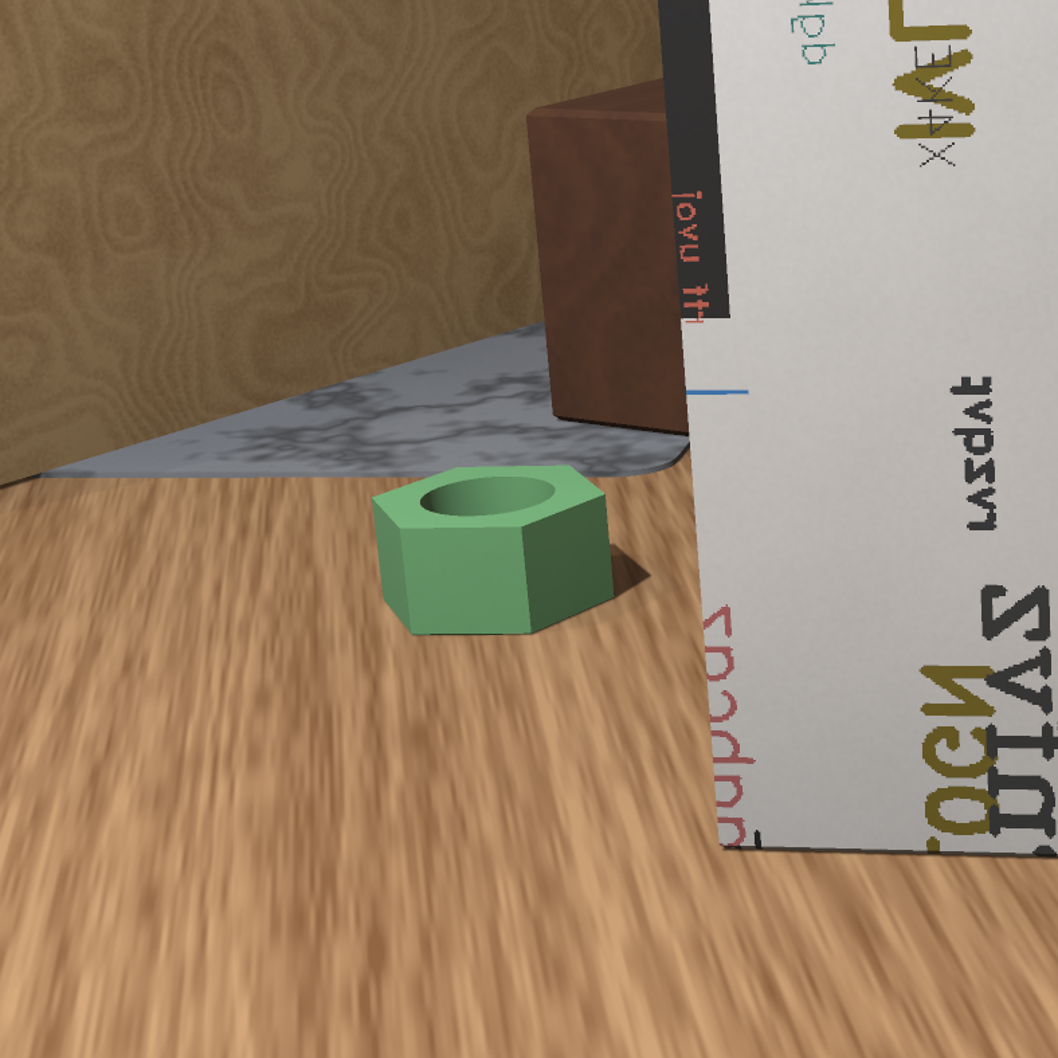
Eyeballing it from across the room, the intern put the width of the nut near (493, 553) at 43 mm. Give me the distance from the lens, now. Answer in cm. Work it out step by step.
Actual size ≈ 3.5 cm
Edge pixels: (379, 560), (608, 541)
Apparent size = √((608 − 379)² + (560 − 541)²) = 230 px
Focal length ≈ 2490 px
Depth = focal length × actual size ÷ apparent size = 2490 × 3.5 ÷ 230 = 37.9 cm
